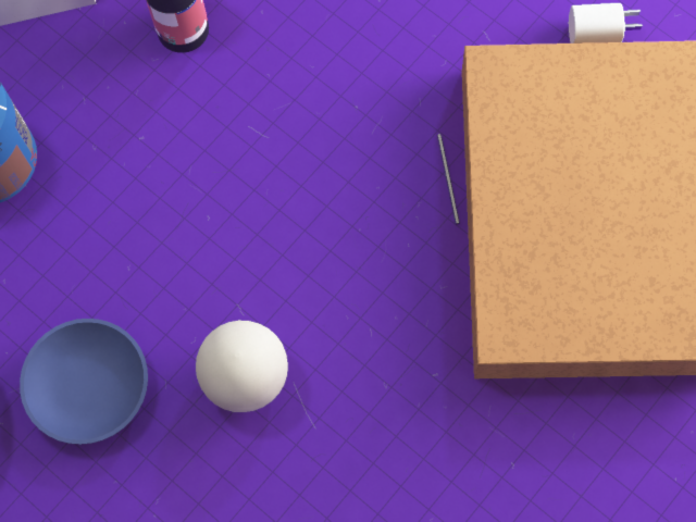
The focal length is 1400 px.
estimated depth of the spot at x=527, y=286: 101.6 cm
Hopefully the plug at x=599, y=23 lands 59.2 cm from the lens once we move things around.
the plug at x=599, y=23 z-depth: 109.8 cm
